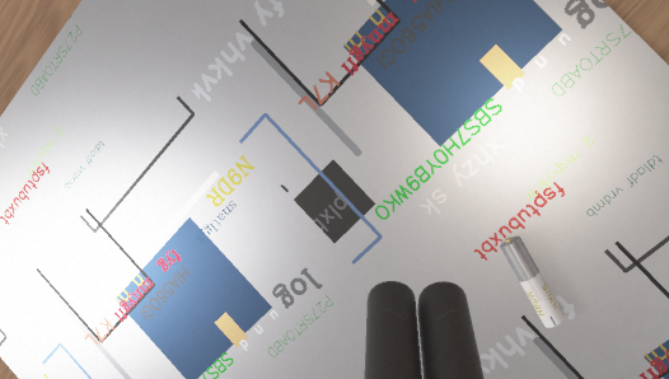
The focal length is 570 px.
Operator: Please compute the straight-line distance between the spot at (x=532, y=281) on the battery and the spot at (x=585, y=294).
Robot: about 28 mm
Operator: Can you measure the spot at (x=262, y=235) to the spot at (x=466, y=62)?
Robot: about 140 mm
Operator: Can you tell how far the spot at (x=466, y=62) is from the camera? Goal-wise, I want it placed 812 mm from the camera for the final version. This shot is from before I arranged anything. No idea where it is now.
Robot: about 260 mm
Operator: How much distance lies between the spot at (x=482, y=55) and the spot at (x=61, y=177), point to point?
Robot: about 251 mm
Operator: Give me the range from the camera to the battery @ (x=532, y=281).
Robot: about 259 mm
